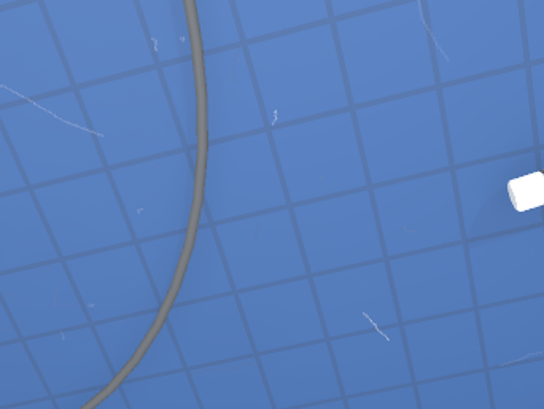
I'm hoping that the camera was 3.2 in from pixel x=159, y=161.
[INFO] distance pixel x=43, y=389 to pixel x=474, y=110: 8.5 in
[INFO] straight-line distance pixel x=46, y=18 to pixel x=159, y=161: 2.4 in
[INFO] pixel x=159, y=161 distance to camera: 9.2 in
